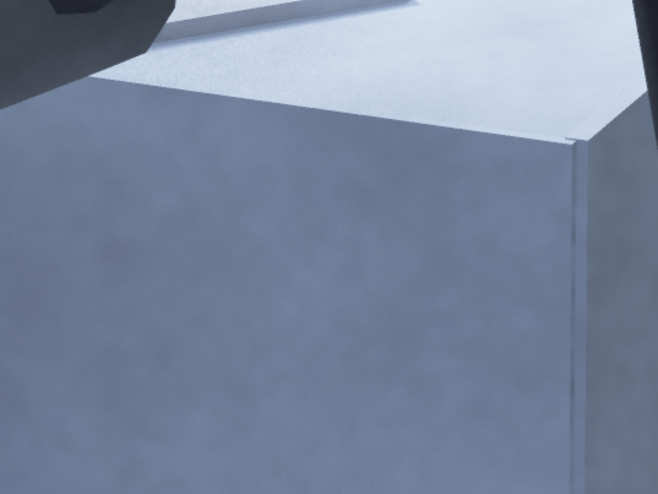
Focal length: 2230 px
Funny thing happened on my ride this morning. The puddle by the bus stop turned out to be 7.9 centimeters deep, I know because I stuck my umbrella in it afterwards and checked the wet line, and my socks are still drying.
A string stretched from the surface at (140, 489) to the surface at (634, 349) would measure 17.7 centimeters.
